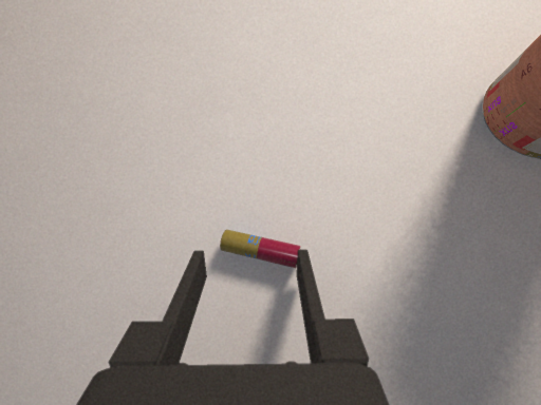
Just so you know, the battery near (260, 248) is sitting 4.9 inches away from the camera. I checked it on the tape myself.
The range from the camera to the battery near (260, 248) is 4.9 inches.
